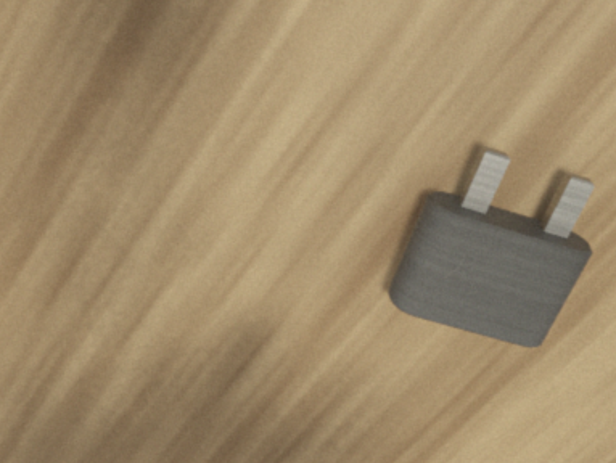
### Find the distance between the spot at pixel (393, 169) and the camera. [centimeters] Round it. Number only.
18

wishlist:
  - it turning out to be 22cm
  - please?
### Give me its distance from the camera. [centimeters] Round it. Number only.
18

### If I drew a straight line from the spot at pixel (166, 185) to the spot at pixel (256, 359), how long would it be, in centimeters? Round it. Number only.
6

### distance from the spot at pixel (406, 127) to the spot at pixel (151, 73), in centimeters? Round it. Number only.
6

